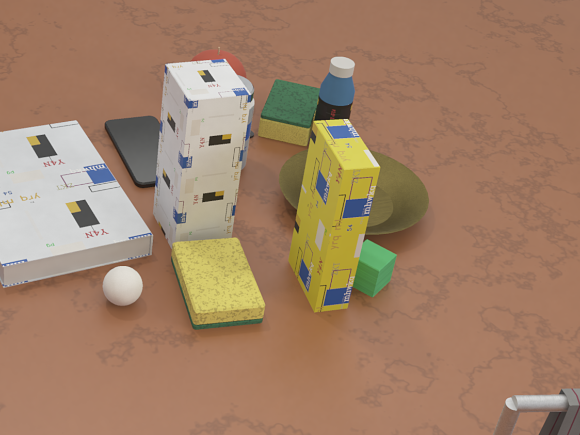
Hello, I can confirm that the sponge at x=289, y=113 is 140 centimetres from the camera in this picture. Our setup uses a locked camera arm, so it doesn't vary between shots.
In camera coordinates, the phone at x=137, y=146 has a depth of 133.3 centimetres.
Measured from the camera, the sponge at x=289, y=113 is 140 centimetres away.
